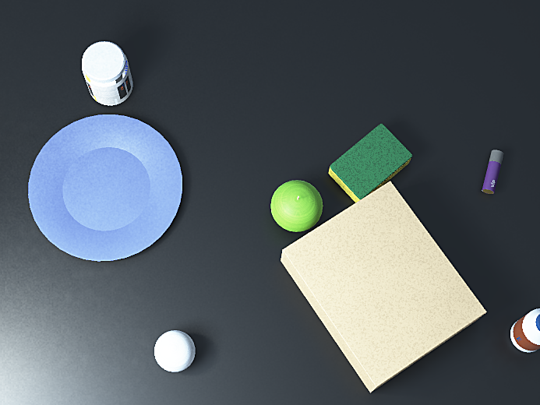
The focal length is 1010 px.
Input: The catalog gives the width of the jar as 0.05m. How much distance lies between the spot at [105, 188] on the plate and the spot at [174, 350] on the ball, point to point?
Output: About 0.21m.
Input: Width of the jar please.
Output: 0.05m.
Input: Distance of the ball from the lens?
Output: About 1.03m.
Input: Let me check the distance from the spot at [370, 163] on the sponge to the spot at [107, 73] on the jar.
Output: About 0.31m.
